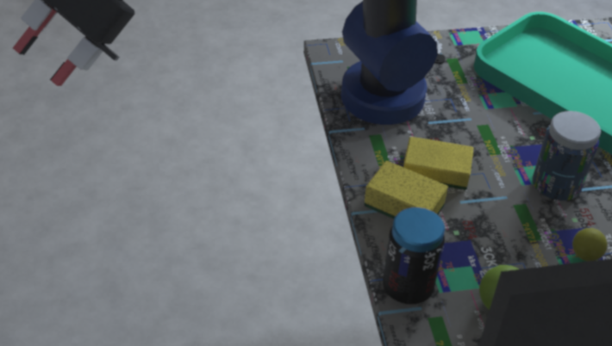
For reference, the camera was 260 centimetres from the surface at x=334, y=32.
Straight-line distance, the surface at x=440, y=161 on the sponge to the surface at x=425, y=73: 15 centimetres.
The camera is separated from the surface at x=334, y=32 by 260 centimetres.
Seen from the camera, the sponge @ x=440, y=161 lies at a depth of 118 centimetres.
